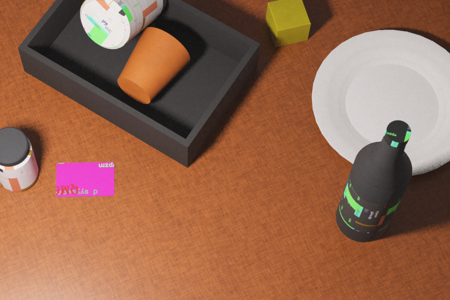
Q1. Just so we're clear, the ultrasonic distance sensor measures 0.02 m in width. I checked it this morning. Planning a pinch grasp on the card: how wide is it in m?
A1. 0.05 m

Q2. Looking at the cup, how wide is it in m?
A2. 0.07 m

